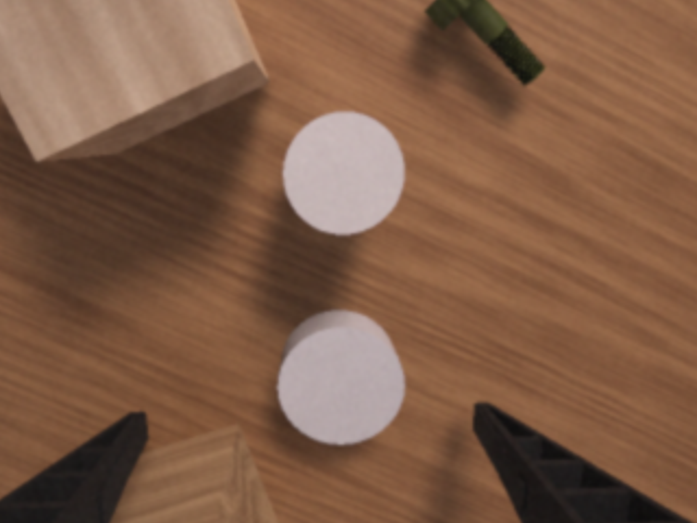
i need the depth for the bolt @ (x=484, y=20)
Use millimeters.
The distance from the camera to the bolt @ (x=484, y=20) is 117mm.
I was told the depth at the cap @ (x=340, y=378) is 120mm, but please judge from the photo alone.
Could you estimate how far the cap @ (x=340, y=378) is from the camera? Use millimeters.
The cap @ (x=340, y=378) has a depth from the camera of 129mm.
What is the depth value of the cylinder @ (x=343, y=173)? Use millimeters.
The camera sees the cylinder @ (x=343, y=173) at a depth of 101mm.
